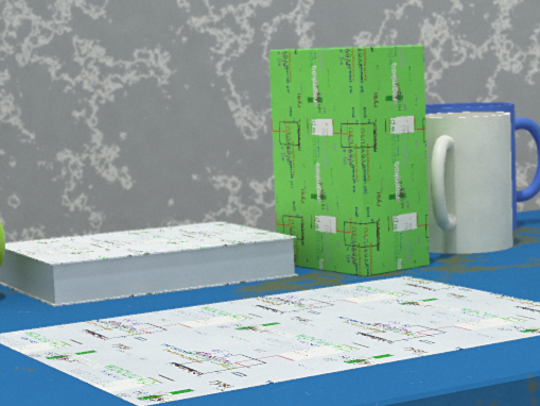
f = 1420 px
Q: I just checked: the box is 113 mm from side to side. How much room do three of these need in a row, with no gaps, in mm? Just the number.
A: 339
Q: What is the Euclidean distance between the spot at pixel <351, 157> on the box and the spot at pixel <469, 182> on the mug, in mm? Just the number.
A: 127
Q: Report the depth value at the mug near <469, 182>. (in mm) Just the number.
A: 1061
